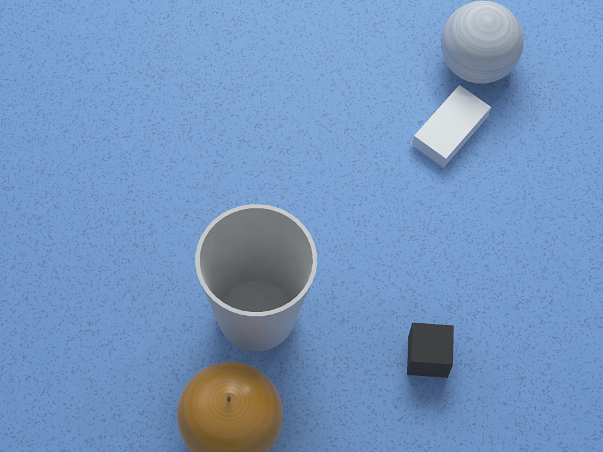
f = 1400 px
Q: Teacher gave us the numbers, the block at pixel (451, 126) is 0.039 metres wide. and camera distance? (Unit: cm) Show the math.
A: Real size = 3.9 cm (your figure)
Endpoints: (435, 112), (467, 140)
Apparent size = sqrt((467 - 435)^2 + (140 - 112)^2) = 43 px
Depth = focal length * real size / apparent size = 1400 * 3.9 / 43 = 127.0 cm
